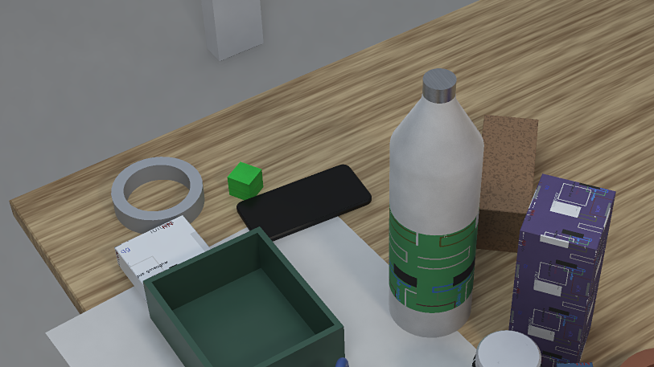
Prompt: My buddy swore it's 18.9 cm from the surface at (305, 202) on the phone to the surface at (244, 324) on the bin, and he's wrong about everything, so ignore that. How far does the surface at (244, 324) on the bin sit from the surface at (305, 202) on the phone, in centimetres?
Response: That's roughly 18.4 cm.

